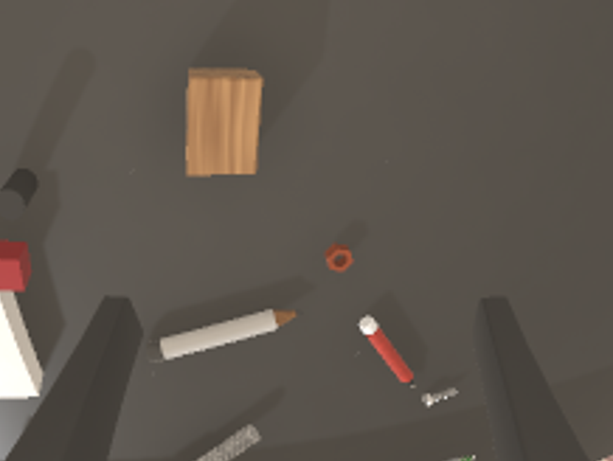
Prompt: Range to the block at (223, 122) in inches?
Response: 10 in.

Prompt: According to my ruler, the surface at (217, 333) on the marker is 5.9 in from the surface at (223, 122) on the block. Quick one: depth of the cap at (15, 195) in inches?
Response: 9.4 in.

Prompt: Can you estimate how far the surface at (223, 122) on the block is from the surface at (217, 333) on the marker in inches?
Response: 5.9 in.

